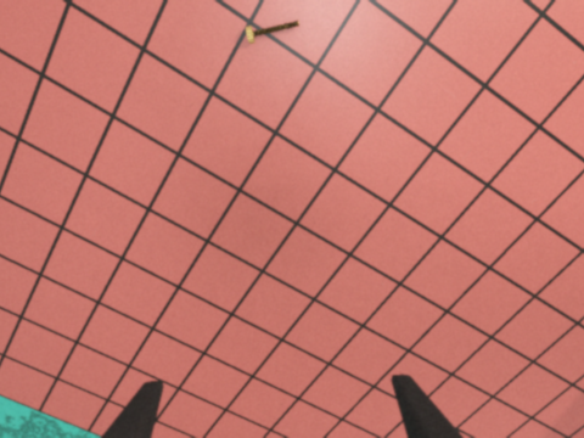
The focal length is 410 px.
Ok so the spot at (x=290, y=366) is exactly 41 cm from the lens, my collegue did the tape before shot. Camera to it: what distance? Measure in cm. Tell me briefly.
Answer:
No need to estimate: it's 41 cm.
